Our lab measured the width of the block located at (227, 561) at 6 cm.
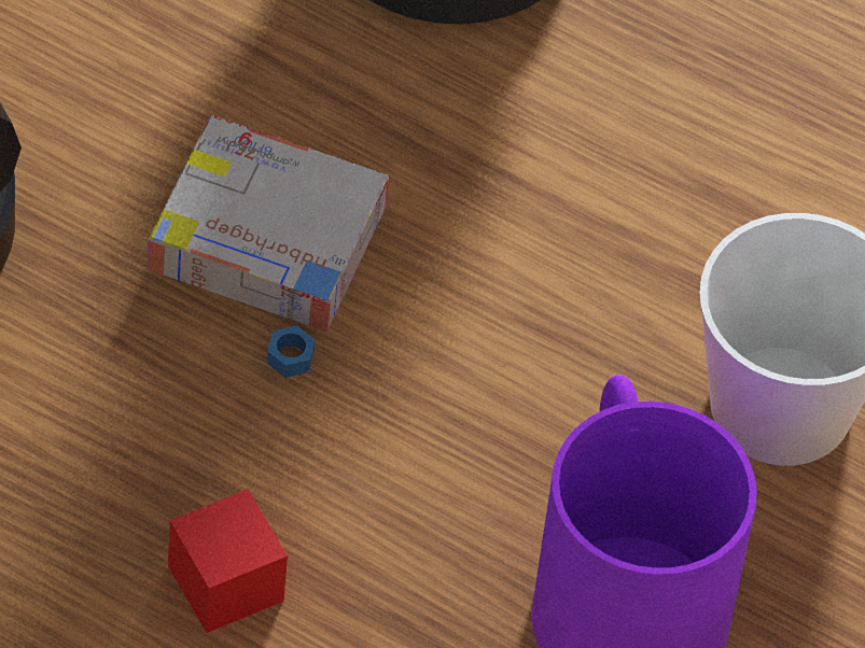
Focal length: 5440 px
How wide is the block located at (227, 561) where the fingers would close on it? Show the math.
Actual span = 6.0 cm, as given
So the width is 6.0 cm.
